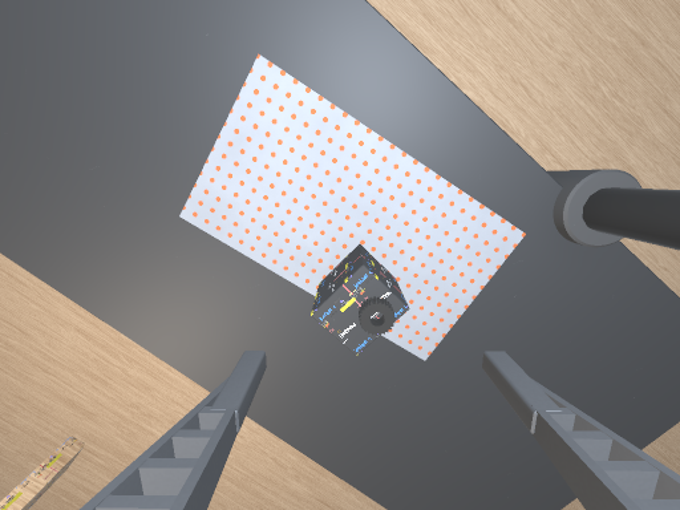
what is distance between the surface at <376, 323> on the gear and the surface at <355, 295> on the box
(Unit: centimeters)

Around 3 cm

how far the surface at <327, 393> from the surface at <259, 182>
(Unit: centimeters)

Around 31 cm

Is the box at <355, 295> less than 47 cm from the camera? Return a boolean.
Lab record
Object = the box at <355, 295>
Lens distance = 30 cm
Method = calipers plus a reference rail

True

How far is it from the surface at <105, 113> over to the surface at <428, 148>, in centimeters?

Around 38 cm

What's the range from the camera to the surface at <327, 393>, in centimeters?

Around 44 cm

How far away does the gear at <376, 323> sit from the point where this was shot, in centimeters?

Around 30 cm

